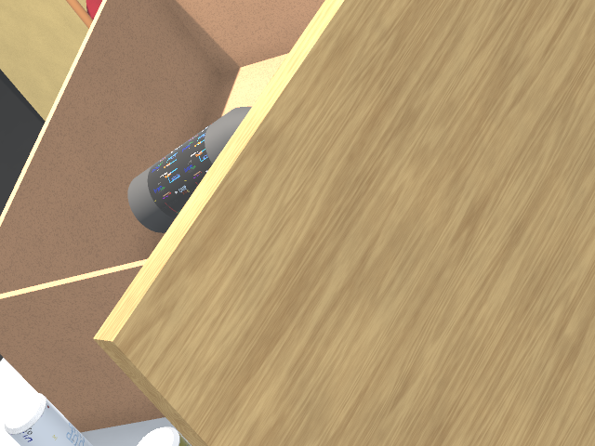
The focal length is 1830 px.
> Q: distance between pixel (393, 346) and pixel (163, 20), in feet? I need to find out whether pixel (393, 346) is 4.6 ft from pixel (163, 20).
The distance is about 3.5 ft.
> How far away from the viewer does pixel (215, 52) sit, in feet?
Depth: 7.9 ft.
